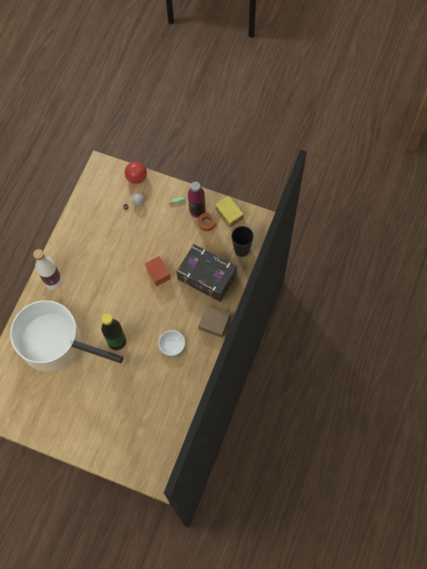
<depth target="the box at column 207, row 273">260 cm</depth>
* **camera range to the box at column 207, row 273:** 260 cm
